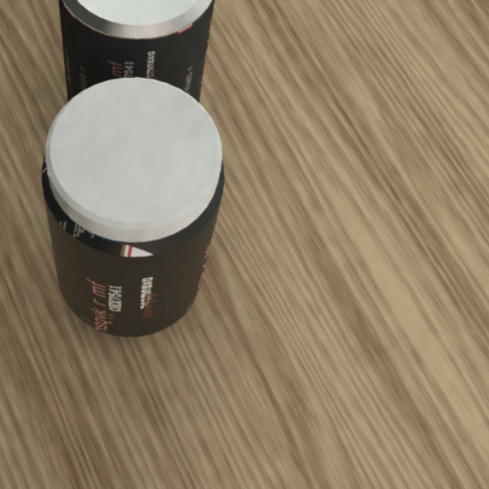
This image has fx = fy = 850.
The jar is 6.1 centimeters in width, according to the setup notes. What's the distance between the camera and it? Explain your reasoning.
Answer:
True span = 6.1 cm, as given
Edge pixels: (46, 207), (218, 207)
Span in the image = 218 - 46 = 172 px
Distance = focal length * true span / span in the image = 850 * 6.1 / 172 = 30.1 cm
